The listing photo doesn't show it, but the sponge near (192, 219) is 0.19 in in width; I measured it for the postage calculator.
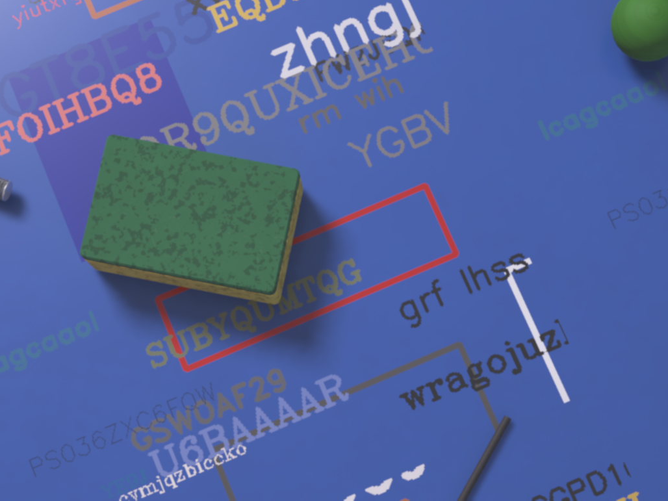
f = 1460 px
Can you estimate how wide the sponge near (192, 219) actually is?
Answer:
Roughly 2.8 in. The 0.19 in figure must have the wrong number or unit.
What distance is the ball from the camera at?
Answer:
30.1 in
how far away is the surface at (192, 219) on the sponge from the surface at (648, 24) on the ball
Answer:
10.2 in
